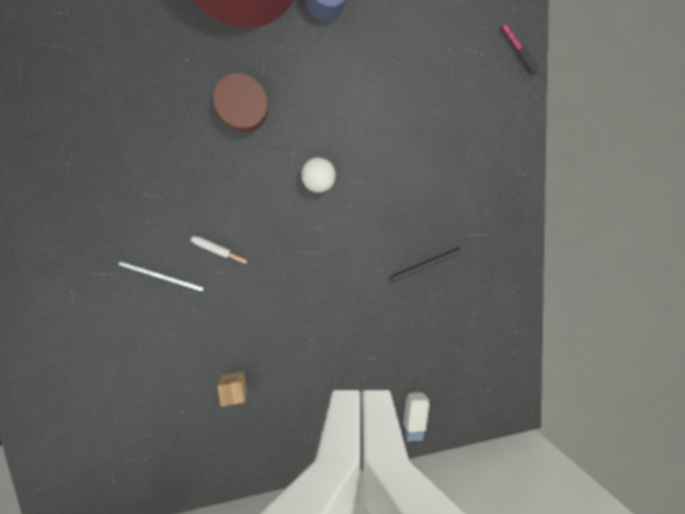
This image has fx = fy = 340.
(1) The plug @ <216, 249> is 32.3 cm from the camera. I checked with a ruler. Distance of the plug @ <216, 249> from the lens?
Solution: 32.3 cm
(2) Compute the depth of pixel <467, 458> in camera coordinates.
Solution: 41.5 cm
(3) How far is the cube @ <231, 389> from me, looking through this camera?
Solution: 32.8 cm
